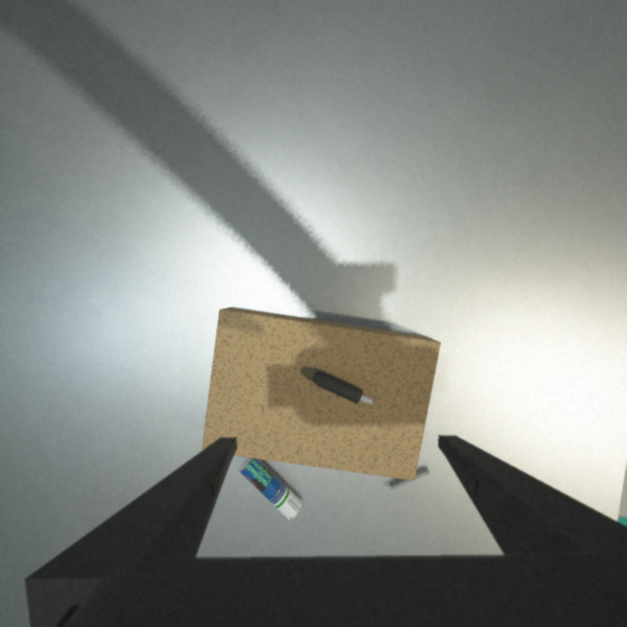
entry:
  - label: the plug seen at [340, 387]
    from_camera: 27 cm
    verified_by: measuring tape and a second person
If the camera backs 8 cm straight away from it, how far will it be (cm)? 35
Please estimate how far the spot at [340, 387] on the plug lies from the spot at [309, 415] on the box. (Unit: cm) 4.7
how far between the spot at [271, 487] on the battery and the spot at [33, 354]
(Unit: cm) 30.3
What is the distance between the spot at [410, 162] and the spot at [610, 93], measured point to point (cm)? 21.9
